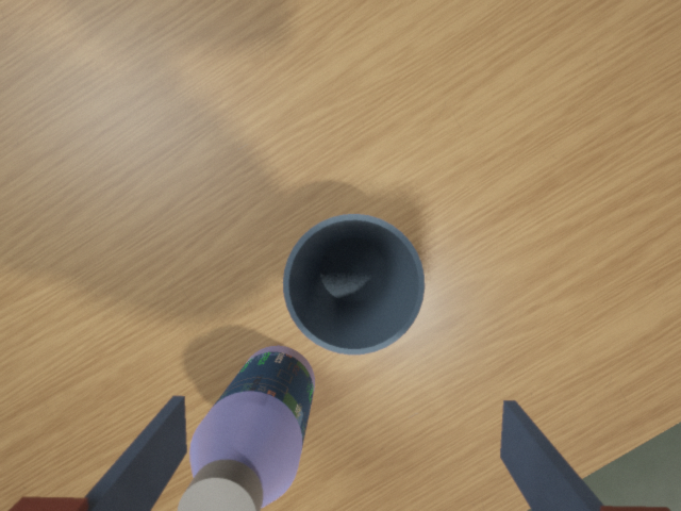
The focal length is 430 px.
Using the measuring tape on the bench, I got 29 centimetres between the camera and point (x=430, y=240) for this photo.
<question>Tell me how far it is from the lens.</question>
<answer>That's 29 centimetres.</answer>
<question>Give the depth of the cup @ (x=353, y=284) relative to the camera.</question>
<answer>The camera is 29 centimetres from the cup @ (x=353, y=284).</answer>
